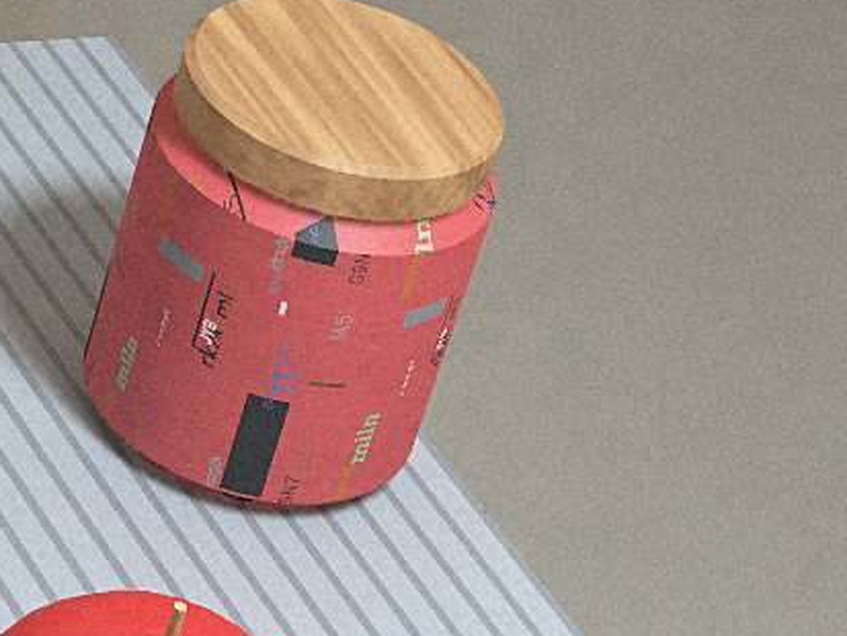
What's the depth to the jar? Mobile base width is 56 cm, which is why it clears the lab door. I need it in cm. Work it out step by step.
Actual size ≈ 7.9 cm
Edges: (127, 195), (460, 306)
Apparent size = √((460 - 127)² + (306 - 195)²) = 351 px
Focal length ≈ 4070 px
Depth = focal length · actual size / apparent size = 4070 · 7.9 / 351 = 91.6 cm
